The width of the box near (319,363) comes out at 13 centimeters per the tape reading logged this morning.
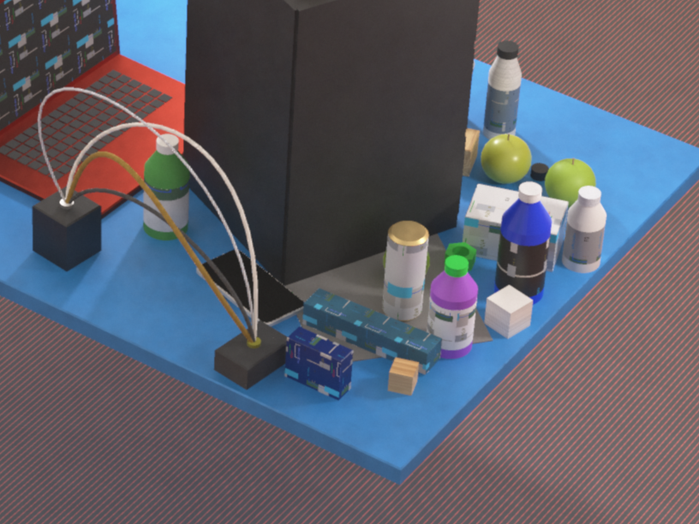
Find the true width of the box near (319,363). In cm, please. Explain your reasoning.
Real size ≈ 13.0 cm (from the question)
There's nothing to calculate: the width is 13.0 cm.
